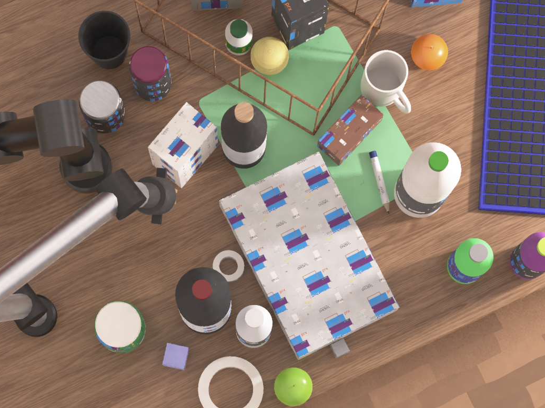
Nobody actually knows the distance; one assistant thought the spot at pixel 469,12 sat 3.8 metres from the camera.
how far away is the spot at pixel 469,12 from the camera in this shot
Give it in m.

3.12 meters.

